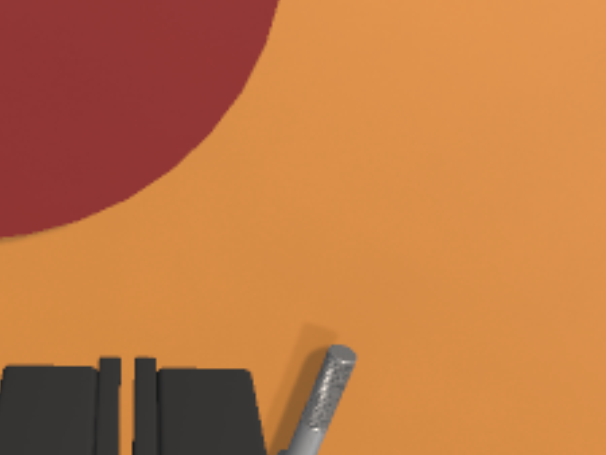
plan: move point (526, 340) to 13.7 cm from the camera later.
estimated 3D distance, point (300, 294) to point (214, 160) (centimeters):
2.9
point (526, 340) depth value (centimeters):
23.3
